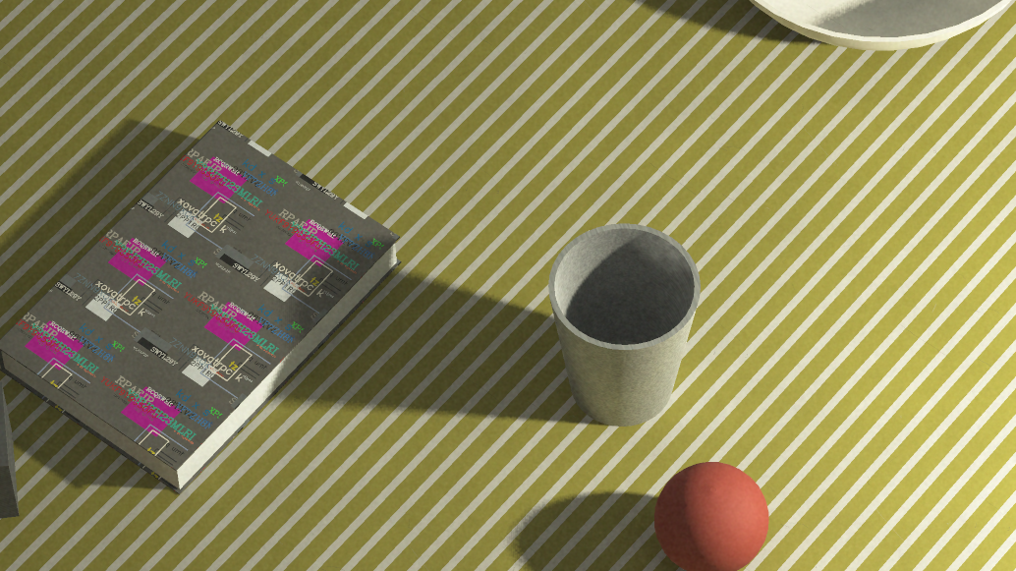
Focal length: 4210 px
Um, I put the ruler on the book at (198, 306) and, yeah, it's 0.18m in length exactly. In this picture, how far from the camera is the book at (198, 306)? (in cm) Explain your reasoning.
Real size = 18.0 cm, as given
Opposite edges: (81, 426), (313, 182)
Size in pixels = √((313 − 81)² + (426 − 182)²) = 337 px
Depth = focal length × real size ÷ size in pixels = 4210 × 18.0 ÷ 337 = 224.9 cm
